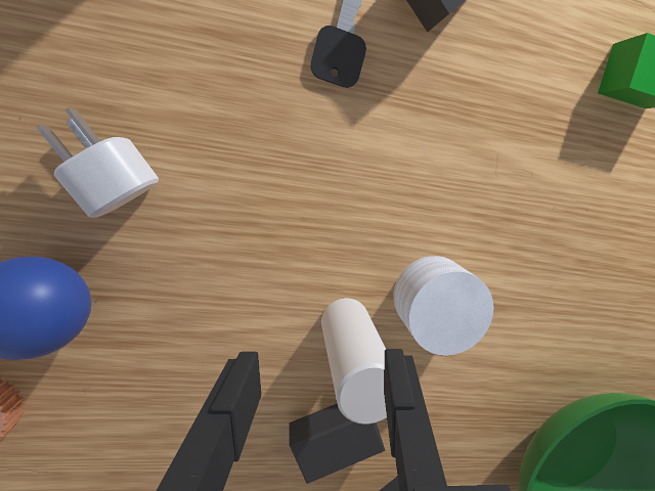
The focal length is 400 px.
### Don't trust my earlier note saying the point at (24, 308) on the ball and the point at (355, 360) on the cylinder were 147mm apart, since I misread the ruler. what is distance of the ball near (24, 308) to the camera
163mm.

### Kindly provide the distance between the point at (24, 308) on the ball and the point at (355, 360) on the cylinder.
127mm.

